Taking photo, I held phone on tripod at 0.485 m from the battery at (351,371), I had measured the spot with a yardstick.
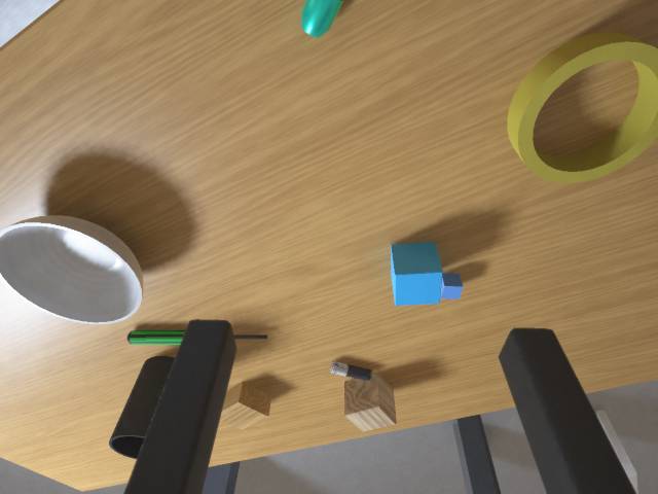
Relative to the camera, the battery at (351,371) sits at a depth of 0.485 m.
